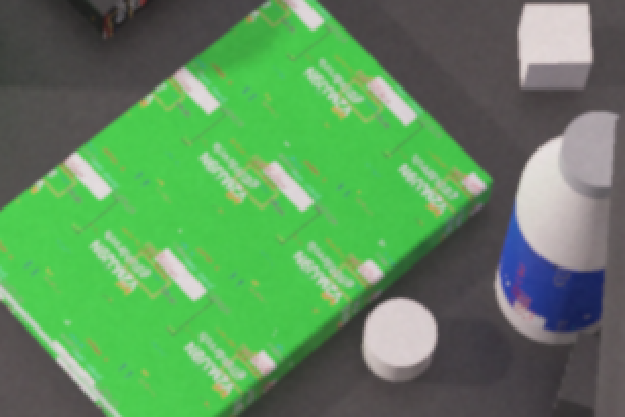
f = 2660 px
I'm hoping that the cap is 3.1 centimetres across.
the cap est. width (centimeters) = 2.8
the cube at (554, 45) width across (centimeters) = 3
